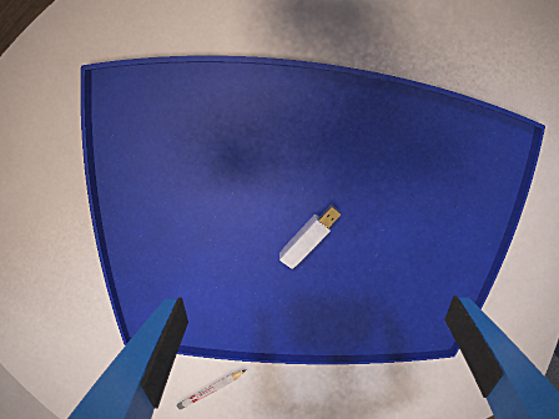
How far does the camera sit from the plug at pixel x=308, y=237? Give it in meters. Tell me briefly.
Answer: 0.189 meters from the camera.
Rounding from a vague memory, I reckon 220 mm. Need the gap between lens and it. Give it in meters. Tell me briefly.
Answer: About 0.189 meters from the camera.
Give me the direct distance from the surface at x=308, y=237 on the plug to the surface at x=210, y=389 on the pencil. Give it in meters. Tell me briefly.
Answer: Around 0.198 meters.
